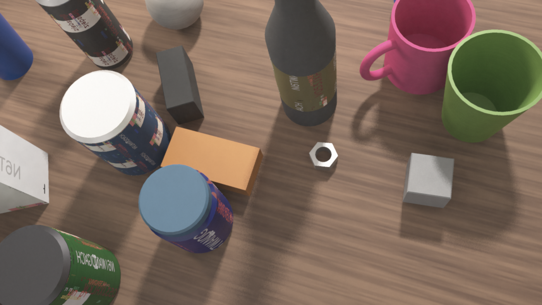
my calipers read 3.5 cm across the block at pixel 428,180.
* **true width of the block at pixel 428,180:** 3.5 cm
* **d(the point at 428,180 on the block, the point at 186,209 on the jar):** 18.7 cm
